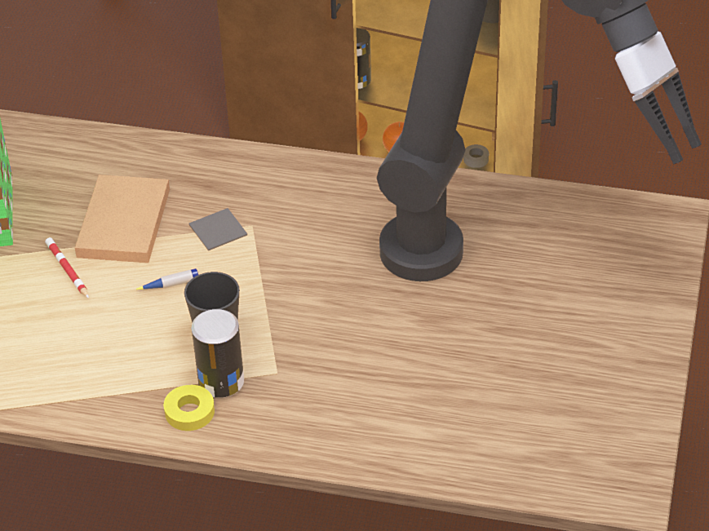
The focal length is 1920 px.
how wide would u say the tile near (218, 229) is Around 0.07 m.
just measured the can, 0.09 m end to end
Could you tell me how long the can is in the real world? 0.09 m.
